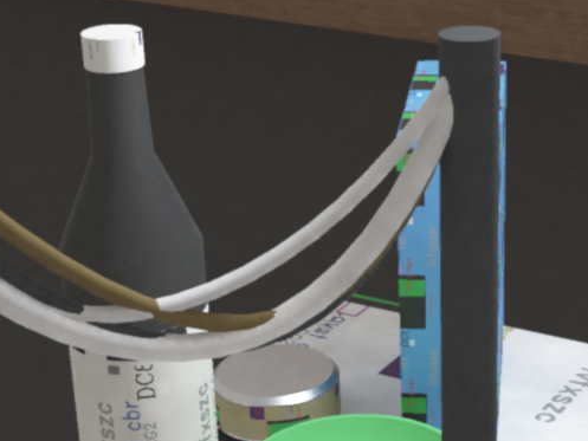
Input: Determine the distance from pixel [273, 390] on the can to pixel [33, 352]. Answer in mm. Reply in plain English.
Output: The vector from pixel [273, 390] on the can to pixel [33, 352] has a length of 2088 mm.
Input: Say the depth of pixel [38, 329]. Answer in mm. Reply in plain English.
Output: Pixel [38, 329] is at a depth of 528 mm.
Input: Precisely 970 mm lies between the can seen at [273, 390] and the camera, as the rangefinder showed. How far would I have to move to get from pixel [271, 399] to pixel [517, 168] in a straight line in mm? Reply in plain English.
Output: Taking depth into account, pixel [271, 399] and pixel [517, 168] are 2960 mm apart.
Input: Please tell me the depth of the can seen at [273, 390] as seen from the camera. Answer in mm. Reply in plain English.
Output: Relative to the camera, the can seen at [273, 390] sits at a depth of 970 mm.
